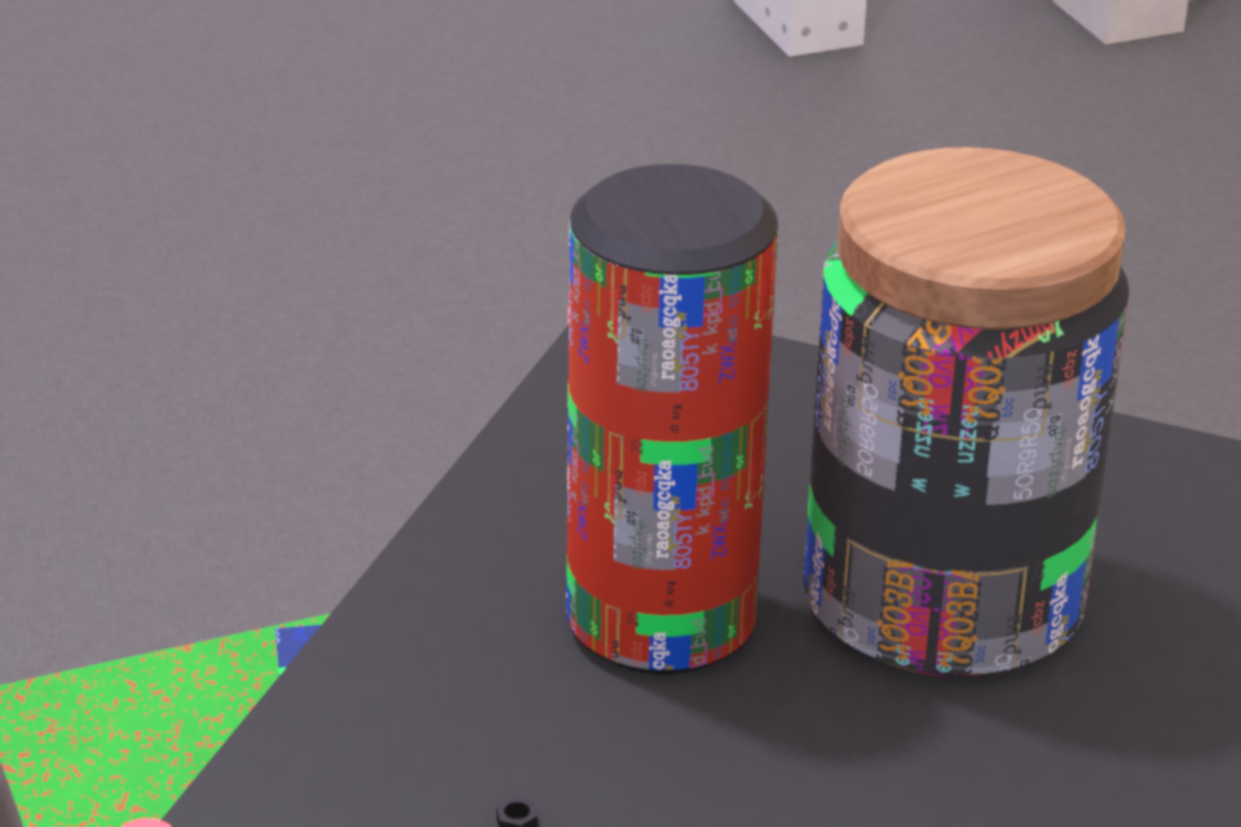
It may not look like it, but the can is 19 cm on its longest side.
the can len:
19 cm
